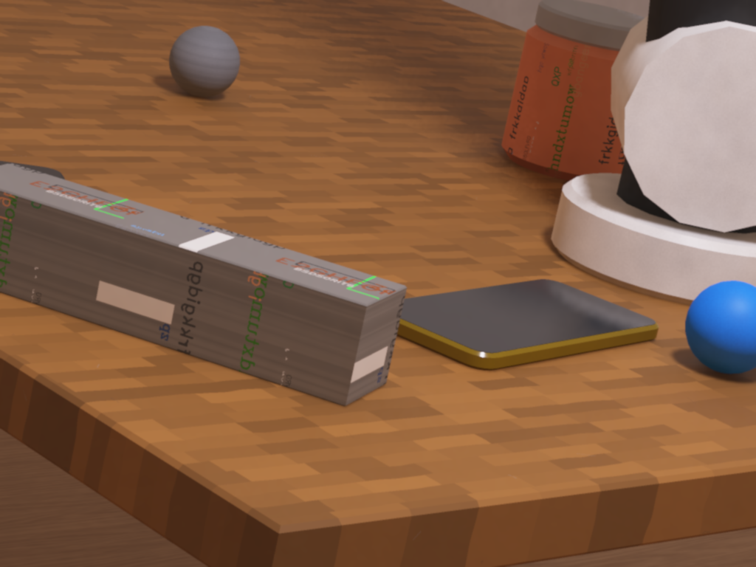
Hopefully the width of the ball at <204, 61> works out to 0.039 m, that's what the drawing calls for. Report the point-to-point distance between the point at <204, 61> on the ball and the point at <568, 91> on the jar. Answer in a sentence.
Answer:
It's about 0.217 m.
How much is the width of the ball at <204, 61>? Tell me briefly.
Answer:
Close to 0.042 m.
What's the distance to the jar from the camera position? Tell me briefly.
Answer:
Estimated at 1.503 m.
